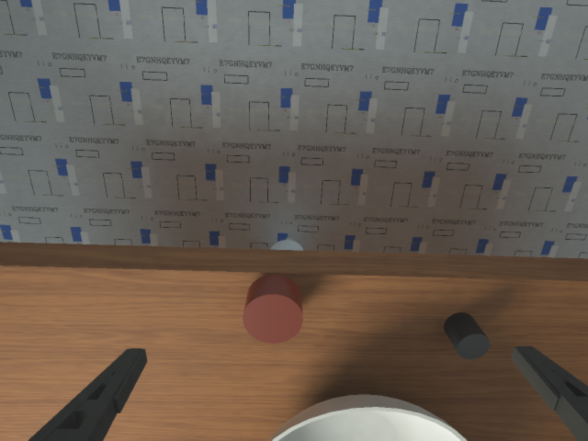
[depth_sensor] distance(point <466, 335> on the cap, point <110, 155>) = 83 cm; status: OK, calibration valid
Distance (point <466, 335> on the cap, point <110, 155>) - 83 cm
